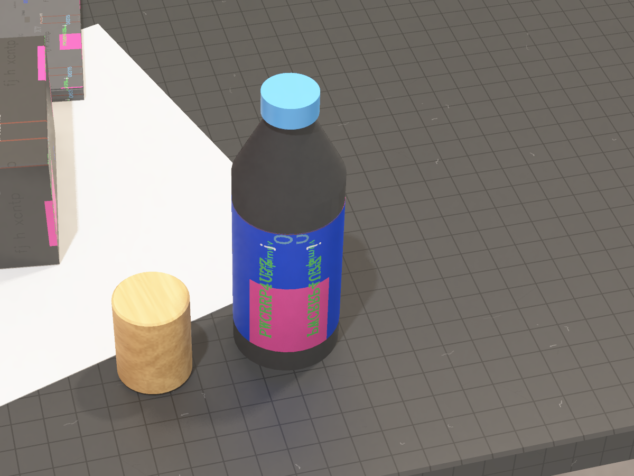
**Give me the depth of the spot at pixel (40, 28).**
112 cm.

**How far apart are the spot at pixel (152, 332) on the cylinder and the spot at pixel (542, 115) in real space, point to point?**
About 36 cm.

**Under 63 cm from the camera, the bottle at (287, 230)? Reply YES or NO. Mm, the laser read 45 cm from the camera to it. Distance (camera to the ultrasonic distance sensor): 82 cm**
YES.

